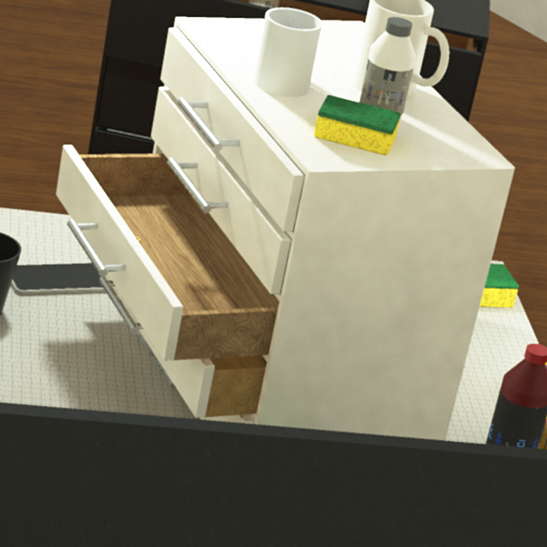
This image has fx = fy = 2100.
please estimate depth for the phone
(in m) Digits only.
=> 2.86
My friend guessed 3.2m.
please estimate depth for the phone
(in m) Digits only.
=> 2.86
